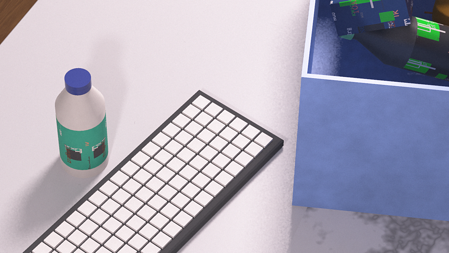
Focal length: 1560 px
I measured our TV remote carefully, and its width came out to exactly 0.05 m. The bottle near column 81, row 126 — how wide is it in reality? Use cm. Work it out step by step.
Depth ≈ 178.5 cm
Endpoints: (57, 125), (106, 120)
Size in the image = √((106 - 57)² + (125 - 120)²) = 49 px
Real size = depth × size in the image / focal length = 178.5 × 49 / 1560 = 5.6 cm
